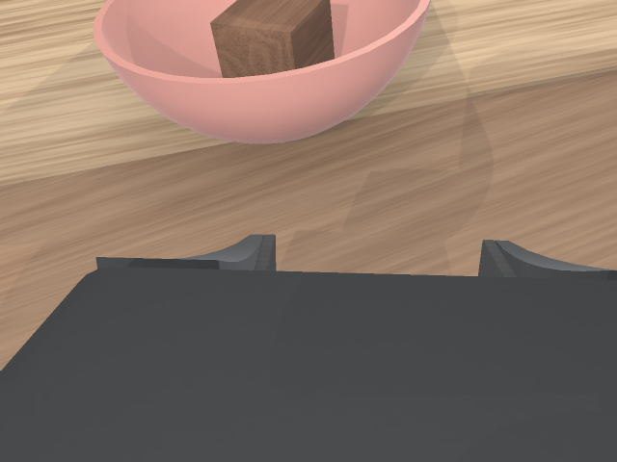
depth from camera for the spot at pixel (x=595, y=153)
Around 204 mm.
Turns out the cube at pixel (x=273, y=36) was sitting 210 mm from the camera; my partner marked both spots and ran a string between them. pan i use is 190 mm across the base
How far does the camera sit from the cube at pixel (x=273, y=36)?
The camera is 210 mm from the cube at pixel (x=273, y=36).
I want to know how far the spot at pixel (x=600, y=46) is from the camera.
Depth: 251 mm.
